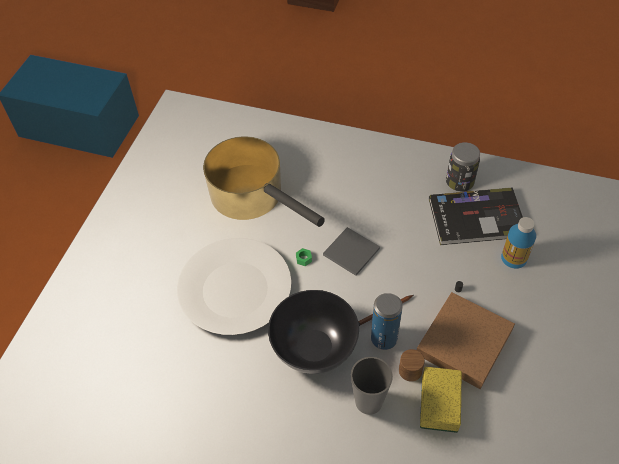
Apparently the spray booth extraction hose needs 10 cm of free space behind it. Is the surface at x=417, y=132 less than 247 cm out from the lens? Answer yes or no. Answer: no
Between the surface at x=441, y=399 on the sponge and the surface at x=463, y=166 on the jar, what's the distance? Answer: That's roughly 53 cm.
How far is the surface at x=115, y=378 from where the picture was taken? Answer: About 140 cm from the camera.
